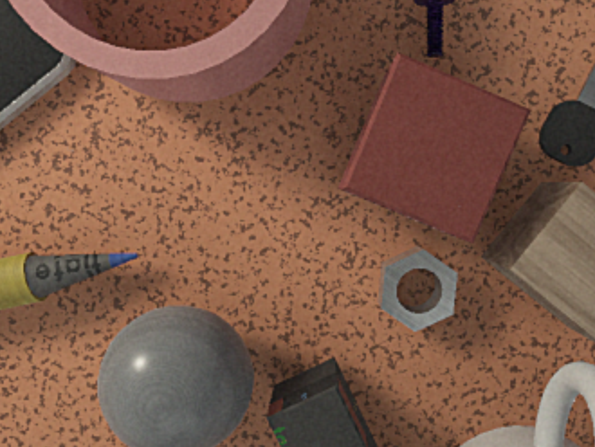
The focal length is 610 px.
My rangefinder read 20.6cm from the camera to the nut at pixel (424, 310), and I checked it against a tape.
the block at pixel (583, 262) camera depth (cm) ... 17.9
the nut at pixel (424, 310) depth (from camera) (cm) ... 20.6
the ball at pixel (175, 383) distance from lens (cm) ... 17.3
